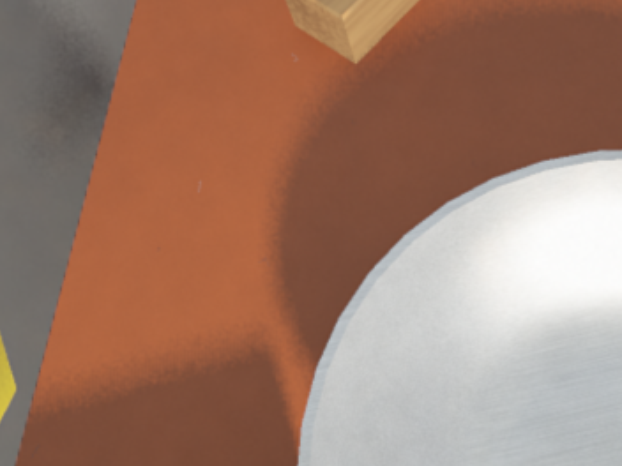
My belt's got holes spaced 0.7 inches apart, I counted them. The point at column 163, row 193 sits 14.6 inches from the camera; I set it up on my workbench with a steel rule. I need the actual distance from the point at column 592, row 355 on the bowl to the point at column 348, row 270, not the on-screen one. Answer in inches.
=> 4.3 inches
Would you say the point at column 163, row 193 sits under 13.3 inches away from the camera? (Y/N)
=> N
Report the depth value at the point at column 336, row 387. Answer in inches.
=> 10.2 inches
